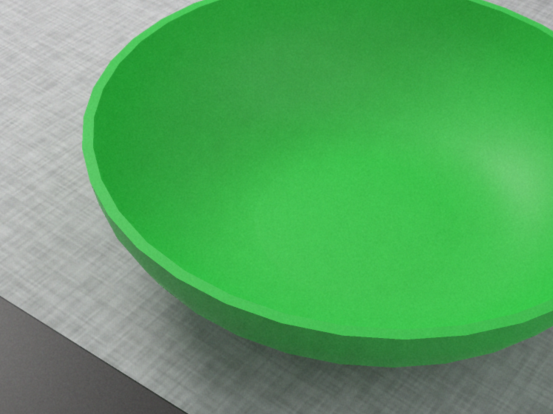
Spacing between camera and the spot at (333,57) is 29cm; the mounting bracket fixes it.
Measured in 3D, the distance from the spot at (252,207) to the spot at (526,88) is 9cm.
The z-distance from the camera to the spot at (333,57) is 29cm.
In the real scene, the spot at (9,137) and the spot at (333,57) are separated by 10cm, point to point.
